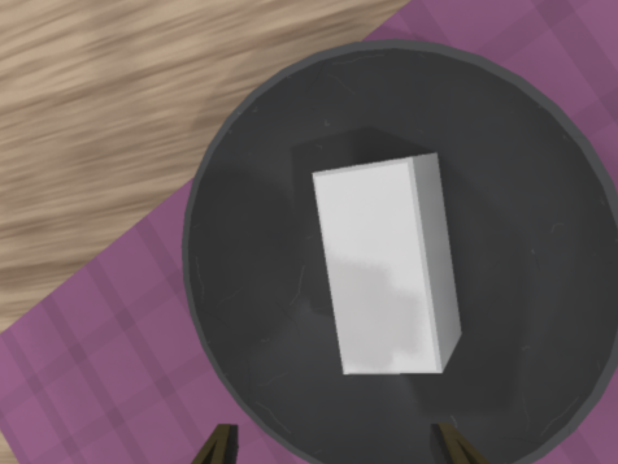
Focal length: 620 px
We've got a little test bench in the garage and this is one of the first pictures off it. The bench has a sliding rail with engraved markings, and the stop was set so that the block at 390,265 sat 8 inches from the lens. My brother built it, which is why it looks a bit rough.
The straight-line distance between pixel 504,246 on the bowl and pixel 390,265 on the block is 2.2 inches.
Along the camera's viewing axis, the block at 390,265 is 8 inches out.
